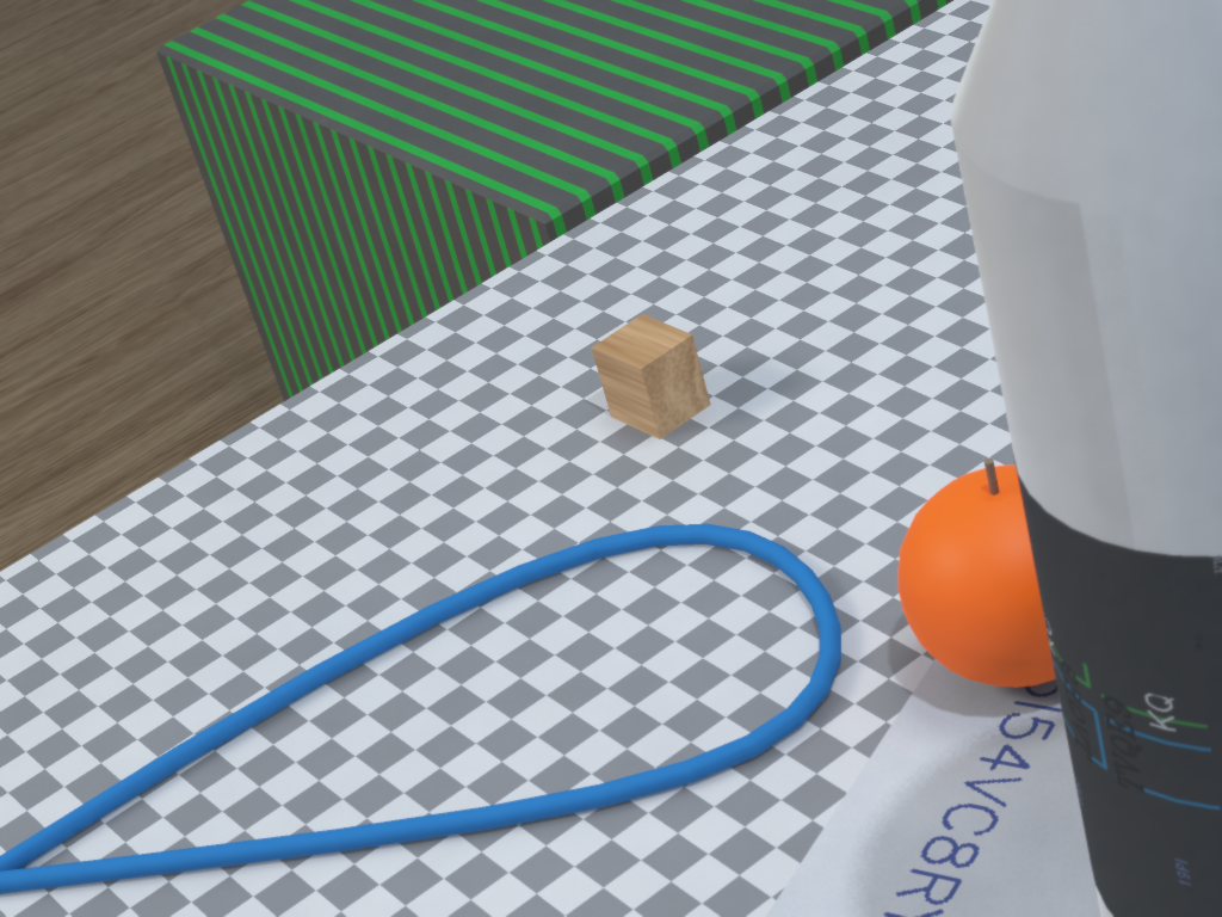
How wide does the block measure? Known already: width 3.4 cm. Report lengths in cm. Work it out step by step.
Real span ≈ 3.4 cm (given)
No estimate is needed, so the answer is 3.4 cm.
